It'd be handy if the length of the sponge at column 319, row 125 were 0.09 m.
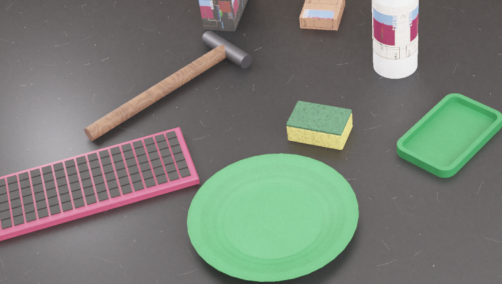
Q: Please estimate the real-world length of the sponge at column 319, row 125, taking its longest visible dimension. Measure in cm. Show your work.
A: Depth ≈ 153.3 cm
Endpoints: (288, 119), (349, 130)
Size in the image = √((349 − 288)² + (130 − 119)²) = 62 px
Focal length ≈ 950 px
True size = depth × size in the image / focal length = 153.3 × 62 / 950 = 10.0 cm
